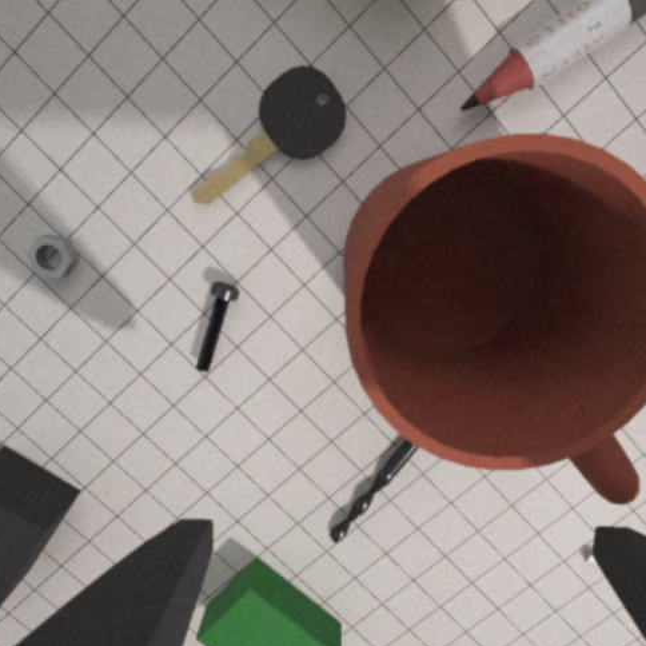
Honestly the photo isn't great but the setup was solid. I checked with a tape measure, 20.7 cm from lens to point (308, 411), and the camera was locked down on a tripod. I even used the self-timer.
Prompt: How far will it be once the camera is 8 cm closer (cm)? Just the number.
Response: 12.7

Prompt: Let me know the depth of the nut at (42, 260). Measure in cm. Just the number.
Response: 19.4

